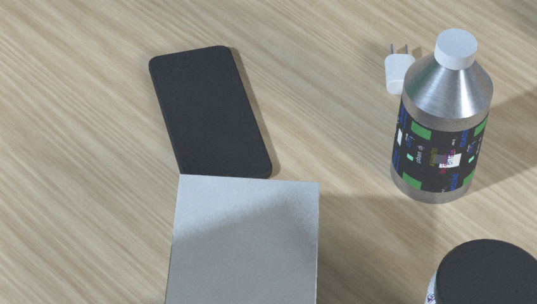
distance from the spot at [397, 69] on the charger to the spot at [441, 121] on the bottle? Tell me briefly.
About 6 in.
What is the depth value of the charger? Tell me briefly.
Maybe 44.7 in.
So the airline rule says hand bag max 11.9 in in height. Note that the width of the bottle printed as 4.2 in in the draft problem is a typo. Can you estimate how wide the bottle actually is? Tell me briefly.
Looks like 2.6 in.
